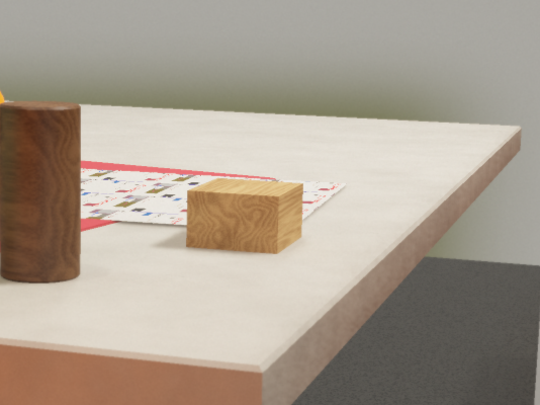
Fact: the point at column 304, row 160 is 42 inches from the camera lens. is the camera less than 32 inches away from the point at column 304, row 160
Nope.
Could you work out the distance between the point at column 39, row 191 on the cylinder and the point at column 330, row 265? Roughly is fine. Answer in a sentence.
The direct distance between the point at column 39, row 191 on the cylinder and the point at column 330, row 265 works out to 6 inches.
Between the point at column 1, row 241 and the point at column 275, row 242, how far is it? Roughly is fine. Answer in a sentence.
The distance from the point at column 275, row 242 to the point at column 1, row 241 is 6 inches.
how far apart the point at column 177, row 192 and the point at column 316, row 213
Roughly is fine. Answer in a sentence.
The distance from the point at column 177, row 192 to the point at column 316, row 213 is 4 inches.
